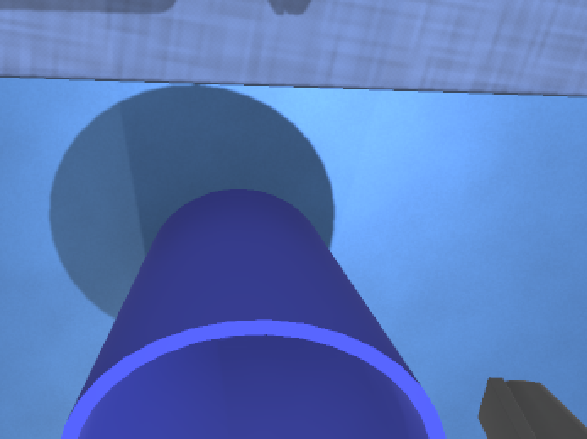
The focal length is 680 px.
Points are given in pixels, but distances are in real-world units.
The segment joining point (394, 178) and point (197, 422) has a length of 8.5 cm.
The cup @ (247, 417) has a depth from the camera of 18.3 cm.
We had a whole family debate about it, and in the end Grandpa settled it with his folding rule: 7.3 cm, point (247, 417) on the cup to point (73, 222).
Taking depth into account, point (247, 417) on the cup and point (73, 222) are 7.3 cm apart.
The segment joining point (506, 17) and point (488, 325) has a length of 9.3 cm.
